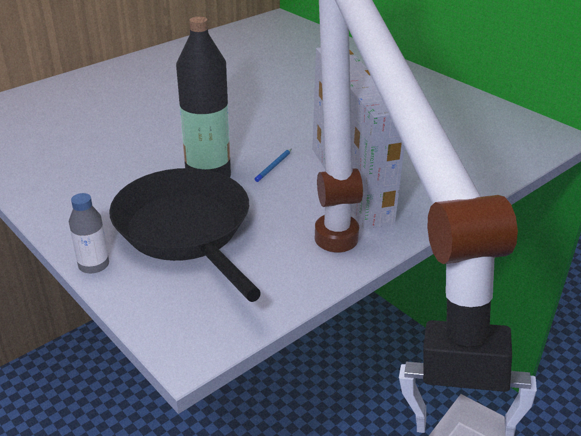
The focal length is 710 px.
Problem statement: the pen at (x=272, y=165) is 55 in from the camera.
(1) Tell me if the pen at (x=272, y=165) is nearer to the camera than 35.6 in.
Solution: No
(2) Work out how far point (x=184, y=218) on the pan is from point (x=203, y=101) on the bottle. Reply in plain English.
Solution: Straight-line distance, point (x=184, y=218) on the pan to point (x=203, y=101) on the bottle: 8.2 in.
